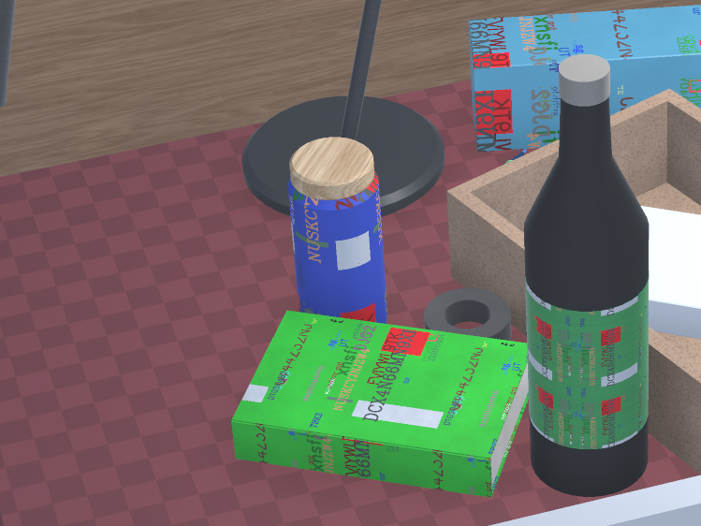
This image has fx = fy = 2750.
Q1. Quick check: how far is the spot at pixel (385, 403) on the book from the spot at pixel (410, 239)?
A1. 23 centimetres

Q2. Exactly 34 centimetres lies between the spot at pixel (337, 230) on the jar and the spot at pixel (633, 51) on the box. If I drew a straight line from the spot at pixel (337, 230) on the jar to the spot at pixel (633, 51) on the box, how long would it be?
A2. 34 centimetres

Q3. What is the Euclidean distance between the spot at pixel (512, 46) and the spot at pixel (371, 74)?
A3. 45 centimetres

